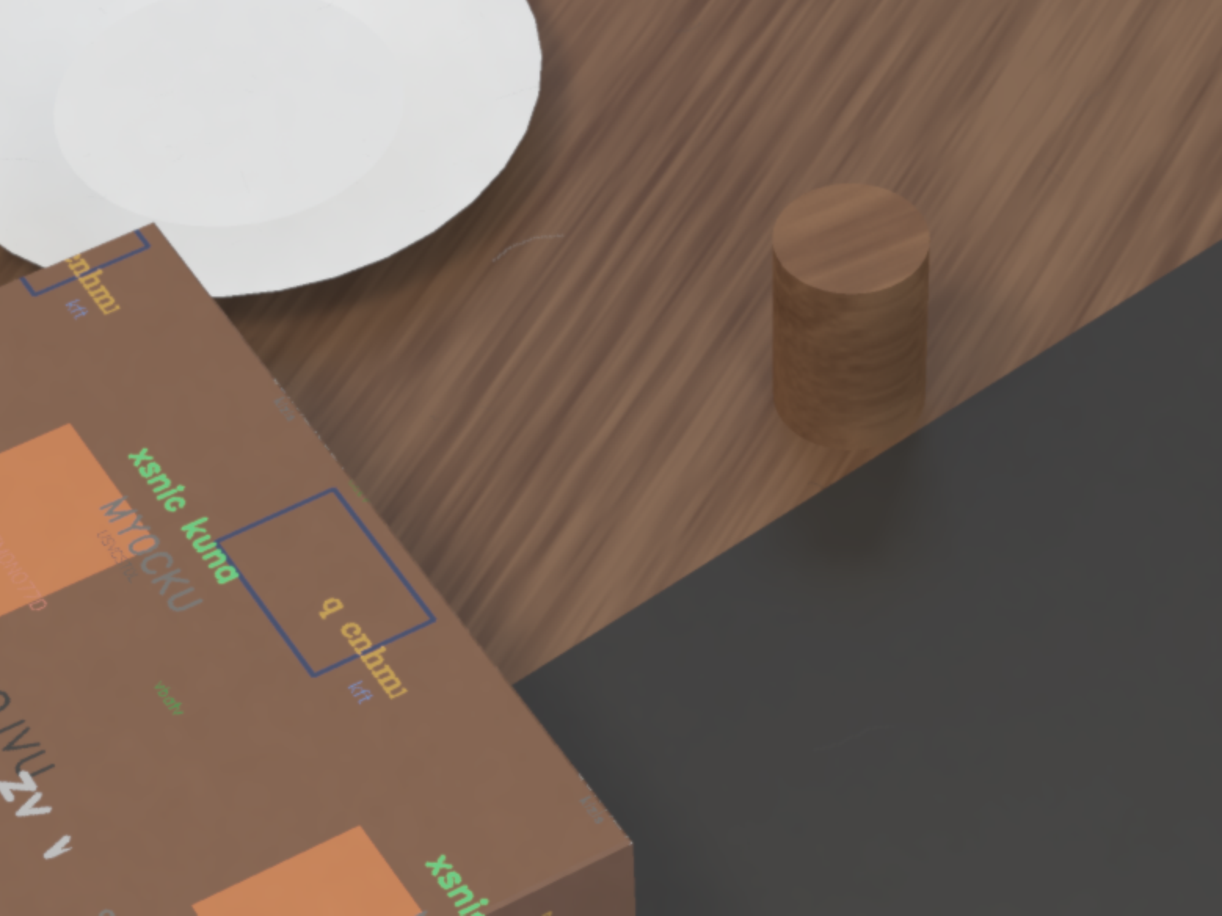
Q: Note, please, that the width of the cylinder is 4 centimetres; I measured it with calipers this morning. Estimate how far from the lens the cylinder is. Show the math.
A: Physical span = 4.0 cm (as stated)
Opposite edges: (774, 316), (926, 316)
Apparent span = 926 - 774 = 152 px
Focal length: about 4930 px
Distance = focal length * physical span / apparent span = 4930 * 4.0 / 152 = 129.7 cm
